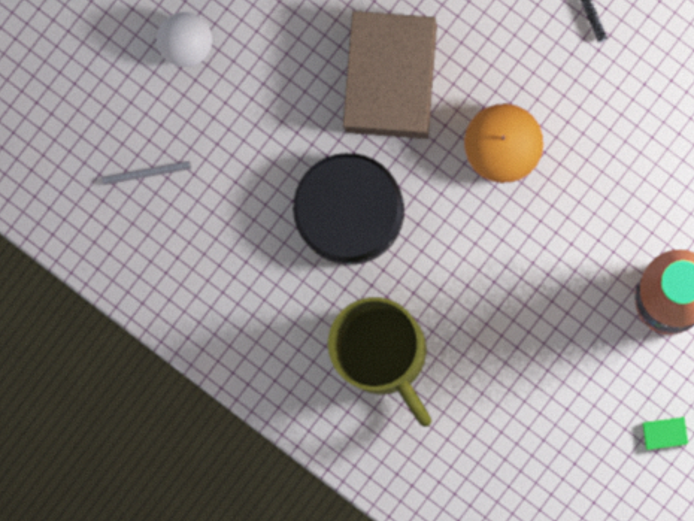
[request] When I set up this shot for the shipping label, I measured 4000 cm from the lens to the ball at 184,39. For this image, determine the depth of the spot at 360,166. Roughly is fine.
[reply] It's 203 cm away.
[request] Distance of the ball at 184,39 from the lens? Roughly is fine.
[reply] It looks closer to 204 cm, so I'd double-check that 4000 cm.
